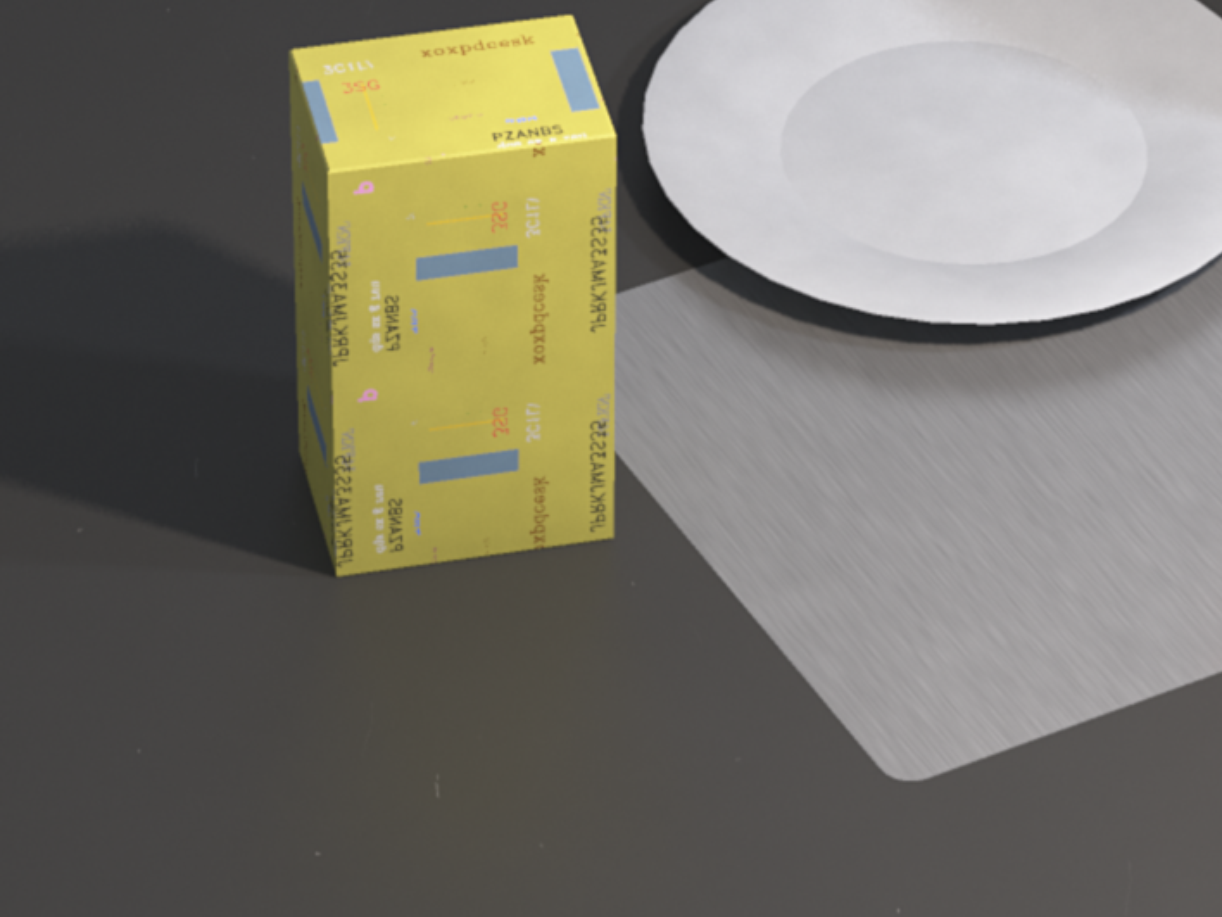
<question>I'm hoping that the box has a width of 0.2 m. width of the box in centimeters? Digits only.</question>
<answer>10</answer>
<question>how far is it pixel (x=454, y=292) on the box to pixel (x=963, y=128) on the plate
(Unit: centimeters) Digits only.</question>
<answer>30</answer>
